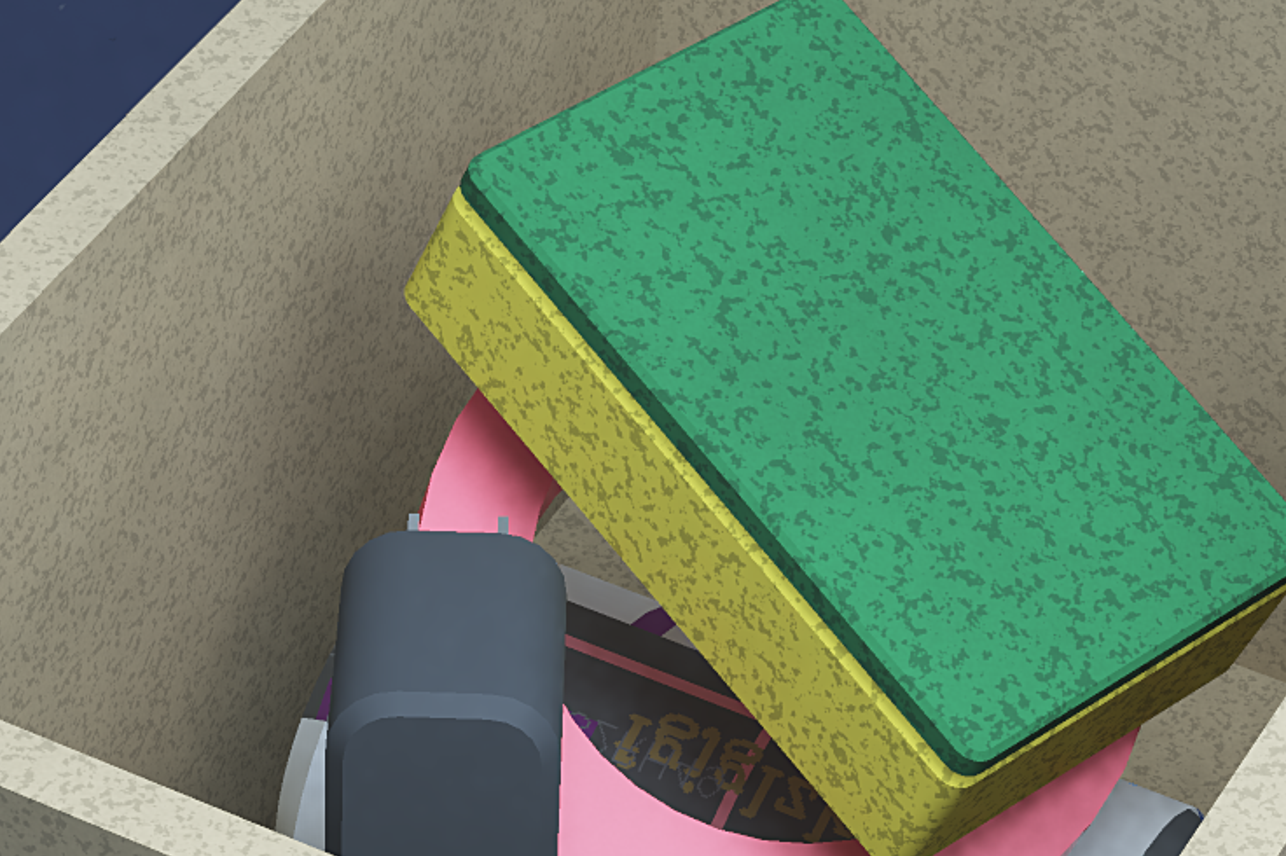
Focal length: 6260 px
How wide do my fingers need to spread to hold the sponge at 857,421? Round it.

0.08 m

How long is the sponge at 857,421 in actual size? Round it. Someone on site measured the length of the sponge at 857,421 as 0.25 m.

0.25 m

